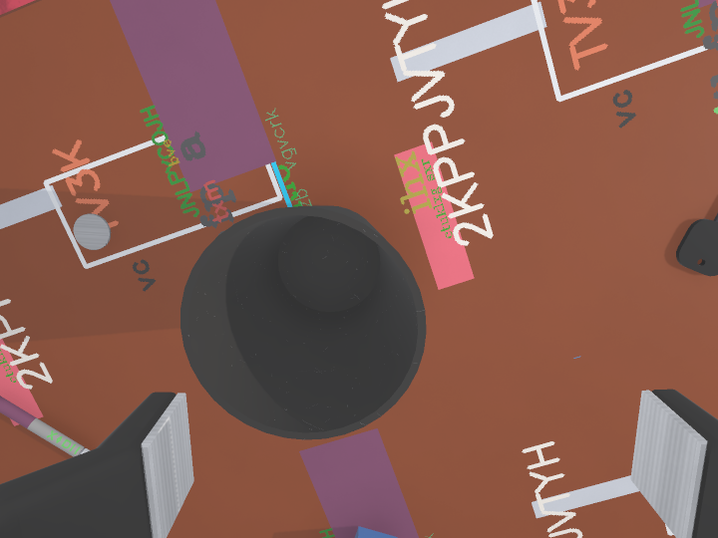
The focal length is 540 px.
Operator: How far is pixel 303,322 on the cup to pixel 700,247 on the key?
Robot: 213 millimeters
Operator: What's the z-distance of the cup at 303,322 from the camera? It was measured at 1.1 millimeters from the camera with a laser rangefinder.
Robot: 1.1 millimeters can't be right. It looks like about 283 millimeters.
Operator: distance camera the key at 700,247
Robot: 285 millimeters
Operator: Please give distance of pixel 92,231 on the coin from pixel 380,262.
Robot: 159 millimeters
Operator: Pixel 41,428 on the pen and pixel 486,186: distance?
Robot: 295 millimeters
